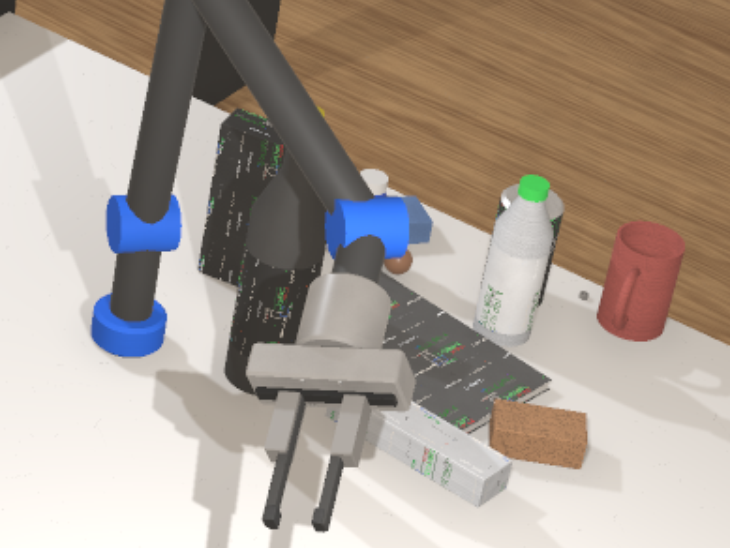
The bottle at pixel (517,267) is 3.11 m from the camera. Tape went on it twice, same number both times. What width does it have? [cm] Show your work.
Depth = 311.0 cm (as stated)
Opposite edges: (488, 253), (545, 266)
Apparent size = √((545 - 488)² + (266 - 253)²) = 58 px
Focal length ≈ 3100 px
Actual size = depth · apparent size / focal length = 311.0 · 58 / 3100 = 5.8 cm
